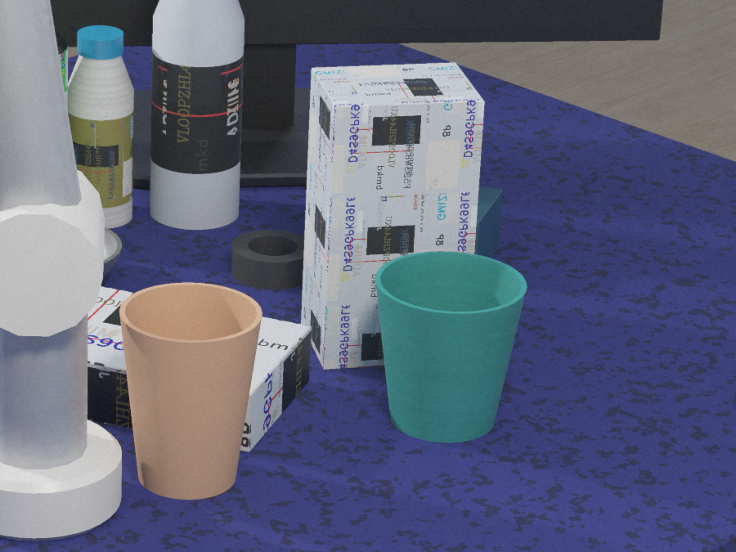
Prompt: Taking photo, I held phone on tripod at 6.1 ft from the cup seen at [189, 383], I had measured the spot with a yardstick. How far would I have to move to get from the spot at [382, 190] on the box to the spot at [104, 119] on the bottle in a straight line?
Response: 1 ft

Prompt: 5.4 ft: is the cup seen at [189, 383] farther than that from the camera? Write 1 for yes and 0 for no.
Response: 1

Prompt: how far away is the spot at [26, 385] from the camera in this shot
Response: 6 ft

